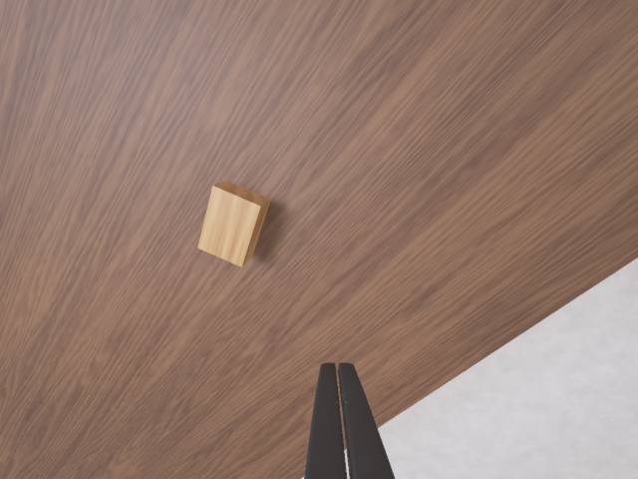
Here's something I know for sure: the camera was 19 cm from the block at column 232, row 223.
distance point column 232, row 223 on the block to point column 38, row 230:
17.7 cm.
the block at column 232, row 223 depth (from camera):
19 cm.
